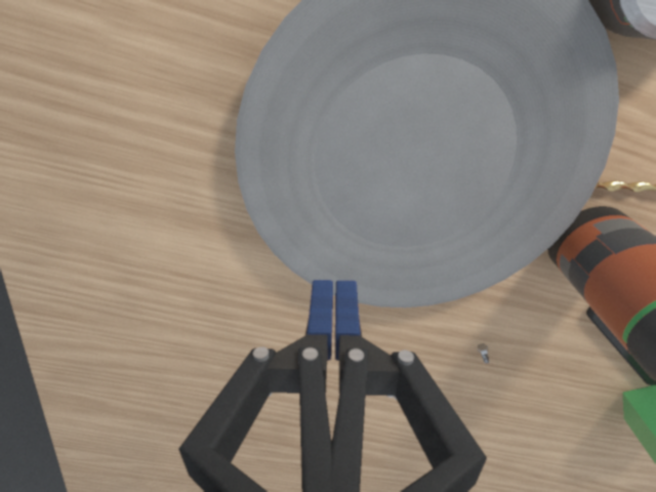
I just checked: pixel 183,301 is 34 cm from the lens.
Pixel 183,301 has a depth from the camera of 34 cm.
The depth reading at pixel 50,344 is 37.8 cm.
